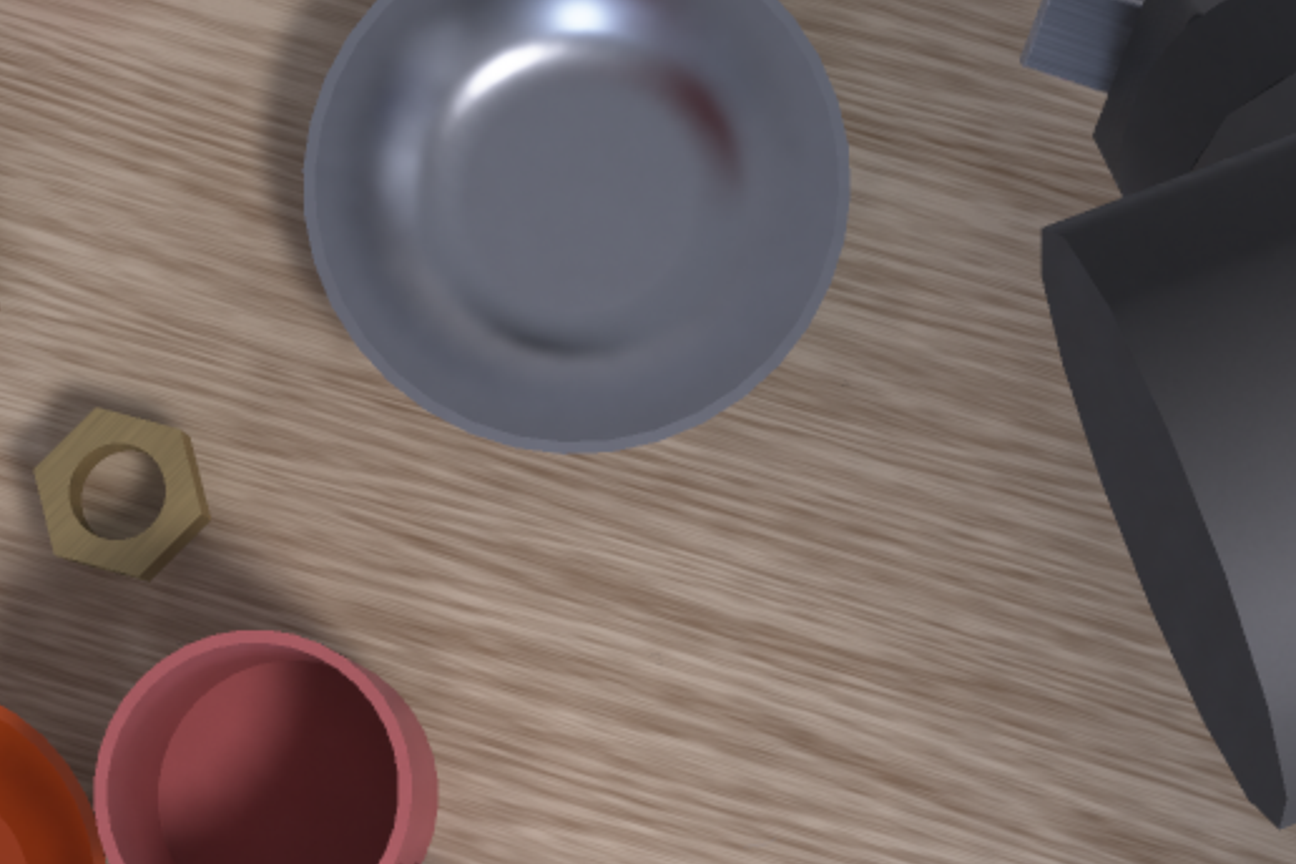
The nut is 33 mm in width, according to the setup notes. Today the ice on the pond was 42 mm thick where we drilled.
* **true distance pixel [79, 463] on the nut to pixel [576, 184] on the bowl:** 111 mm.
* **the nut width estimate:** 33 mm.
